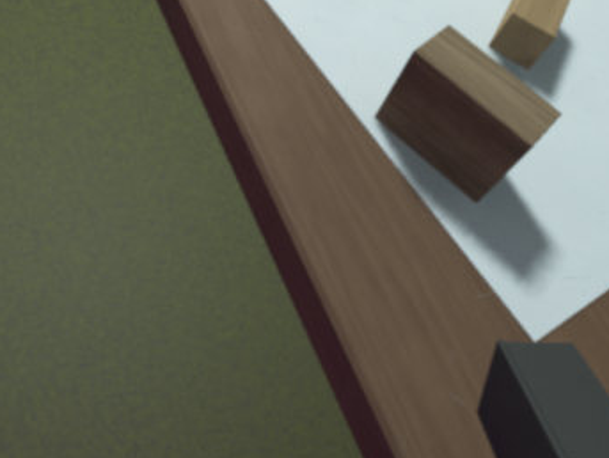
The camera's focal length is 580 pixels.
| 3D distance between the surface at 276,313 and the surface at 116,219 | 35.1 cm. |
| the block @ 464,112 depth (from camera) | 26.1 cm. |
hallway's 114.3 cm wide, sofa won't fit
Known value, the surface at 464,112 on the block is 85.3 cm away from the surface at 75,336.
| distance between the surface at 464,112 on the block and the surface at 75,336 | 85.3 cm. |
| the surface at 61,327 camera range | 94.6 cm. |
